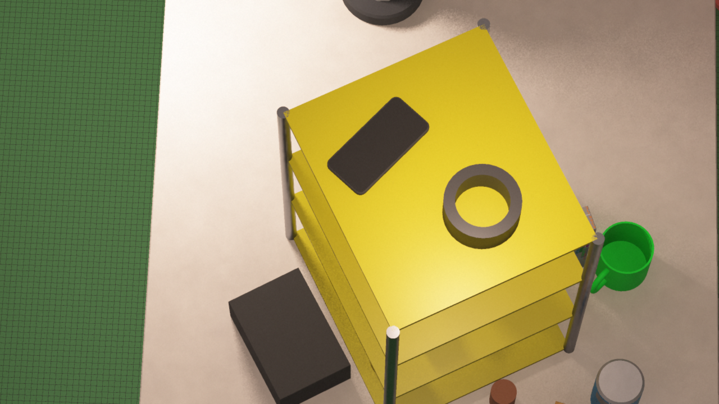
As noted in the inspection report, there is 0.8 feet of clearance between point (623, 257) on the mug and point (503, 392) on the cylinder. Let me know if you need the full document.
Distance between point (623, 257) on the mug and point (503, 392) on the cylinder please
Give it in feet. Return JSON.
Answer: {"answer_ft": 0.8}
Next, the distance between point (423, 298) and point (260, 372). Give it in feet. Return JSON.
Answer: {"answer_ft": 1.5}
